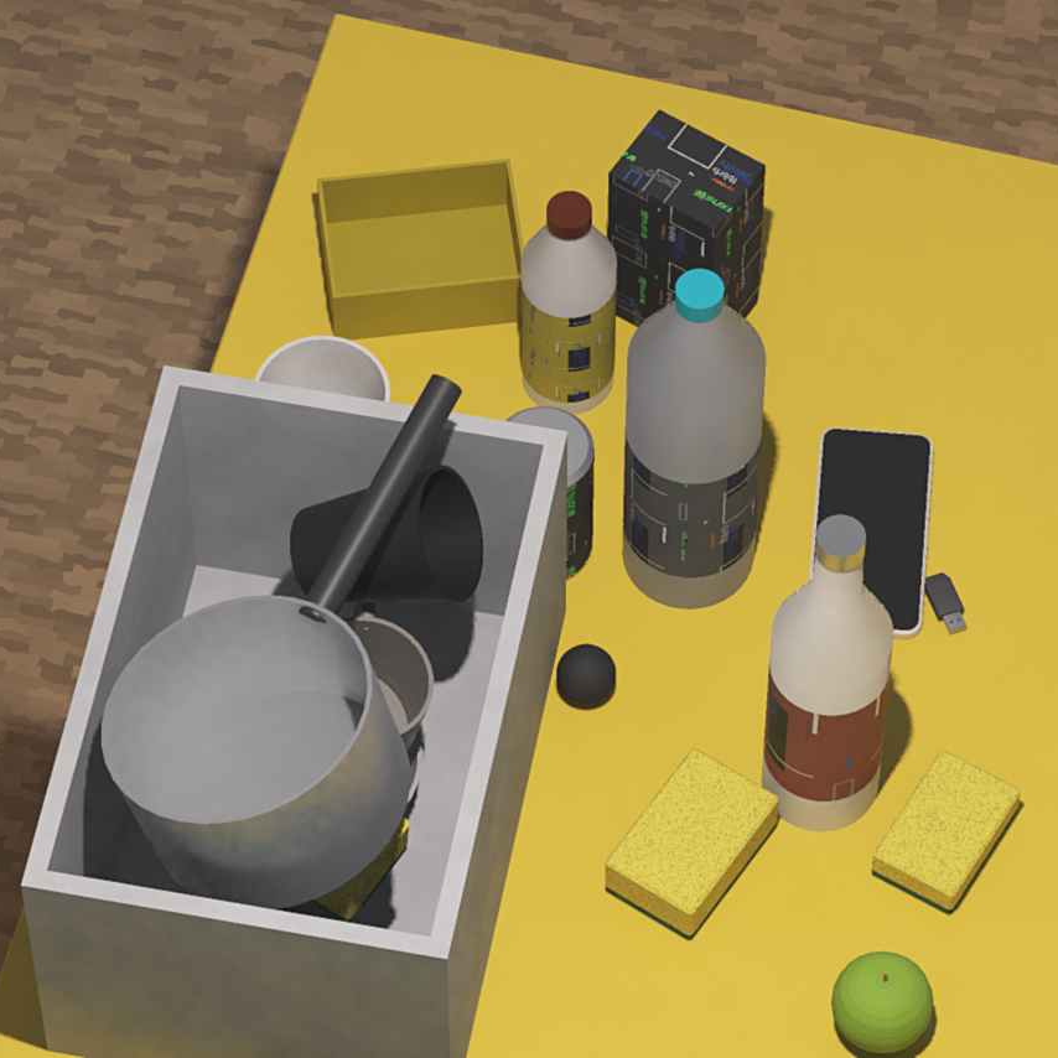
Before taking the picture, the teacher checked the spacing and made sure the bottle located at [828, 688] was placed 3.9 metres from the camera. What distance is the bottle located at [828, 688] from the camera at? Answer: 3.9 metres
